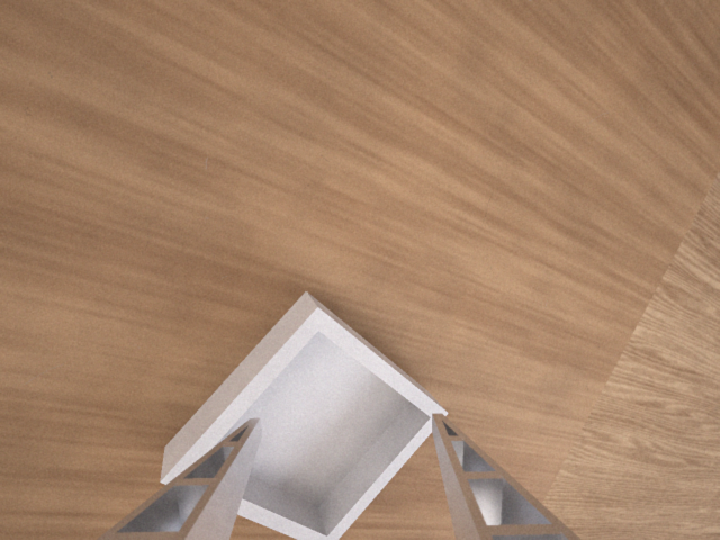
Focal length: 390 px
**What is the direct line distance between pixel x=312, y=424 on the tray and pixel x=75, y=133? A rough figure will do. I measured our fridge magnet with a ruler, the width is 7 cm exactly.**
The distance from pixel x=312, y=424 on the tray to pixel x=75, y=133 is 16 cm.

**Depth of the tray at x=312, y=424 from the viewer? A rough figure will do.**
Measured from the camera, the tray at x=312, y=424 is 19 cm away.

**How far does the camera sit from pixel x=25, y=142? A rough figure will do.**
The depth of pixel x=25, y=142 is 13 cm.

